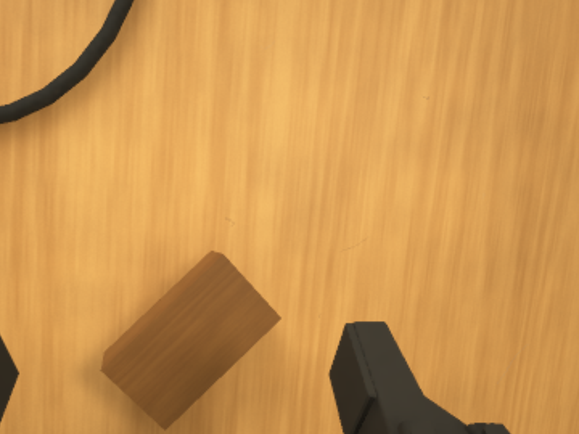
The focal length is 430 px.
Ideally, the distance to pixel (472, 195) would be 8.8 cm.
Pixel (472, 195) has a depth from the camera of 22.9 cm.
